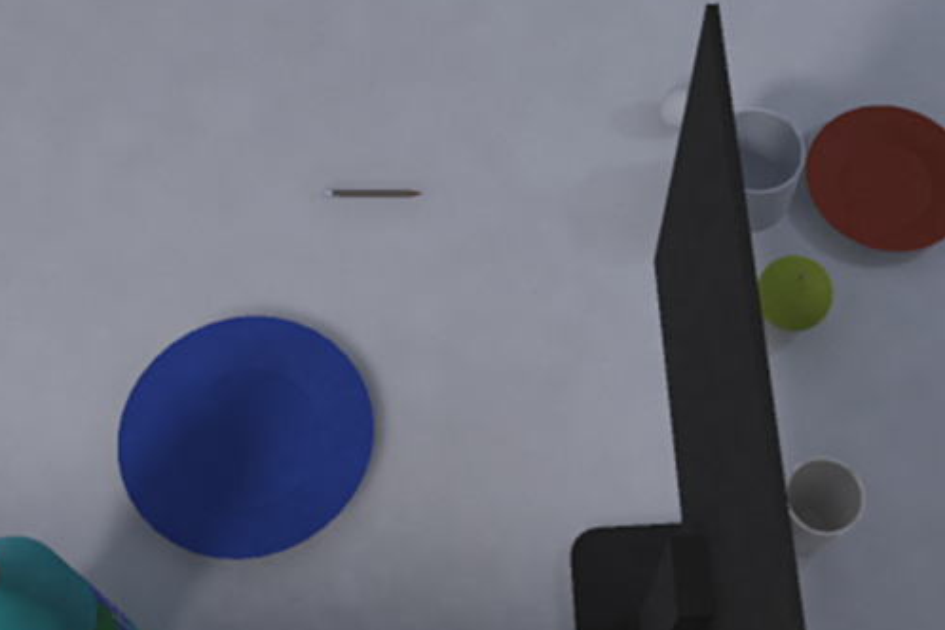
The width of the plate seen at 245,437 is 22.8 centimeters.
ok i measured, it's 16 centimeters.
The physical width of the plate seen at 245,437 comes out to 16 centimeters.
